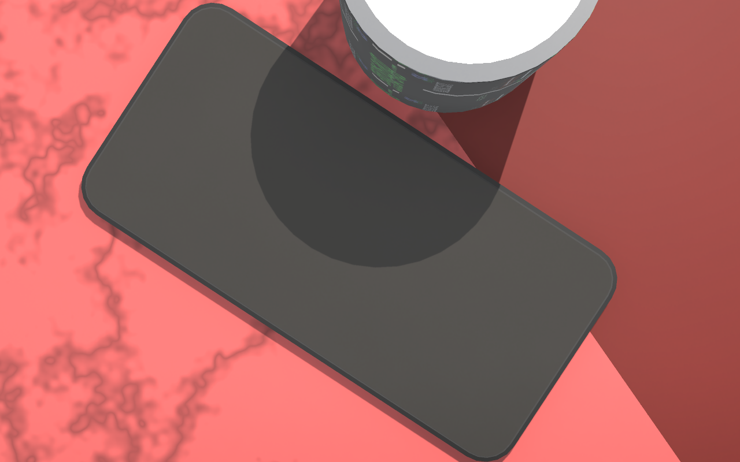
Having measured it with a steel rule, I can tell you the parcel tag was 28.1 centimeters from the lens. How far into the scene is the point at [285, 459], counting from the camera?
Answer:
I'd estimate 47.9 centimeters.
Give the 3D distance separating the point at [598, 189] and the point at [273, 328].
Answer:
Looks like 11.1 centimeters.
